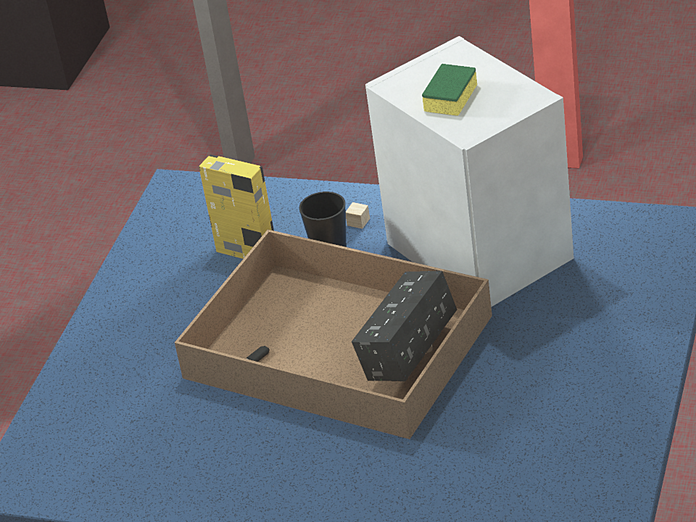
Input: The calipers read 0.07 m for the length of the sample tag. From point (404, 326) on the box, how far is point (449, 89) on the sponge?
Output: 0.37 m
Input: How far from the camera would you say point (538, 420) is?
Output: 3 m
